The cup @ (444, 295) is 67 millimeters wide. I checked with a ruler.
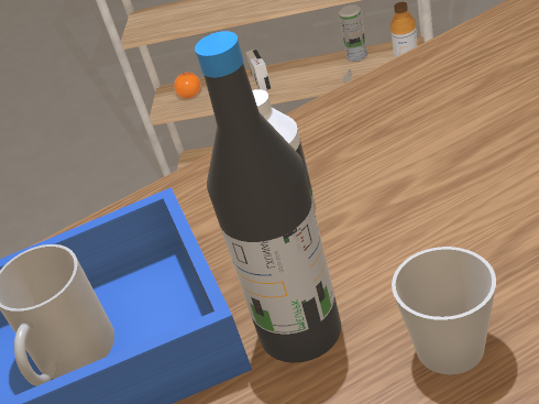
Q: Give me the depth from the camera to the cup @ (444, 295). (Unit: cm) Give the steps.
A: Physical span ≈ 6.7 cm (as stated)
Opposite edges: (396, 301), (489, 317)
Span in the image = √((489 - 396)² + (317 - 301)²) = 94 px
Focal length ≈ 810 px
Depth = focal length · physical span / span in the image = 810 · 6.7 / 94 = 57.7 cm
